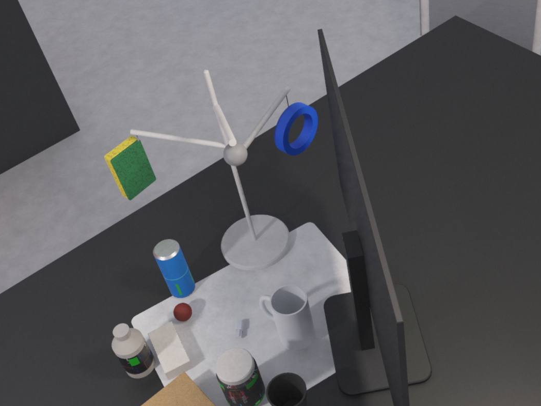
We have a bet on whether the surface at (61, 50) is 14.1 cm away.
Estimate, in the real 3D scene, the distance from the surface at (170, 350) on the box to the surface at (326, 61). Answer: 62.4 cm
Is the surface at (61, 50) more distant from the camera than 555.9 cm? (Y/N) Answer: N
